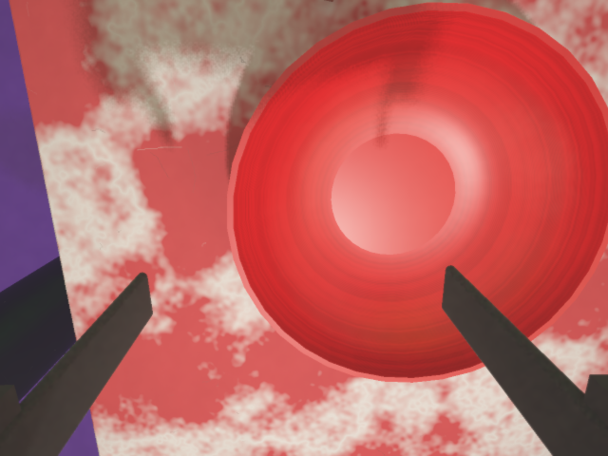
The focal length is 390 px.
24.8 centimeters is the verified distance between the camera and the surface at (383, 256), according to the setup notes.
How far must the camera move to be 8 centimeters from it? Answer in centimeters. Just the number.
16.8
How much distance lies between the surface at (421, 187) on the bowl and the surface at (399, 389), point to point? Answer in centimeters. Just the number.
14.8
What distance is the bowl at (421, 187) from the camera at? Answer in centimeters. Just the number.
23.6
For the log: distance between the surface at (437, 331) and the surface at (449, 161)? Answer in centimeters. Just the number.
10.1
